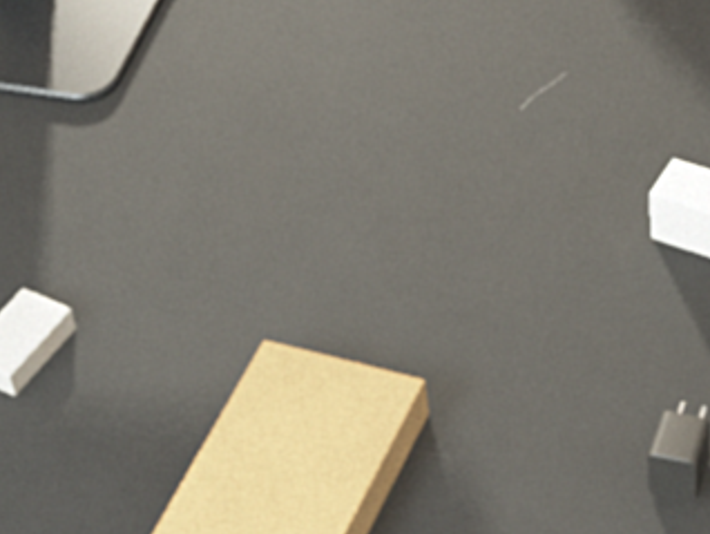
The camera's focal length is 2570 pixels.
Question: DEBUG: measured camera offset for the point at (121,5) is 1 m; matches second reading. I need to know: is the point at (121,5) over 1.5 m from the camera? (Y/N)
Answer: N

